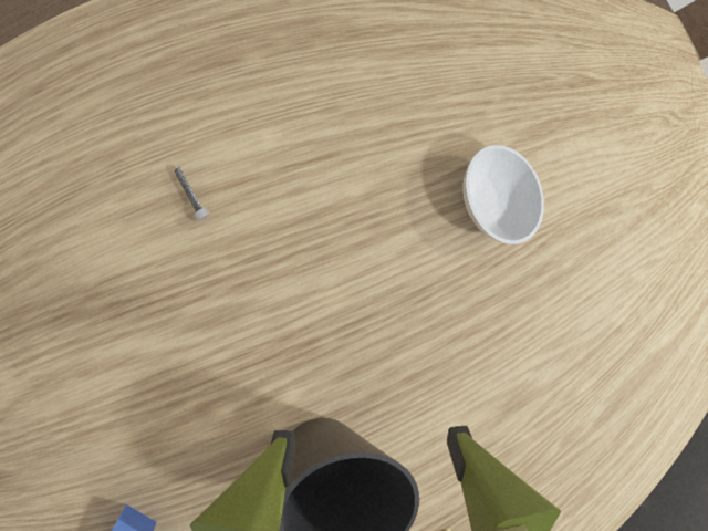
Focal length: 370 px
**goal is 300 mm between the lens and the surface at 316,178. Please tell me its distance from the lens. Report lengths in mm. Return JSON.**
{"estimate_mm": 273}

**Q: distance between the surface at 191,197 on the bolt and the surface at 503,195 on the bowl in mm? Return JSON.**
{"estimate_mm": 265}

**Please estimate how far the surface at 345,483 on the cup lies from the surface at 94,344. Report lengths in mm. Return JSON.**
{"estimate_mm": 217}

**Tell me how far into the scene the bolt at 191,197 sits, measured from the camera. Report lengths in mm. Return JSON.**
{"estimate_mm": 240}

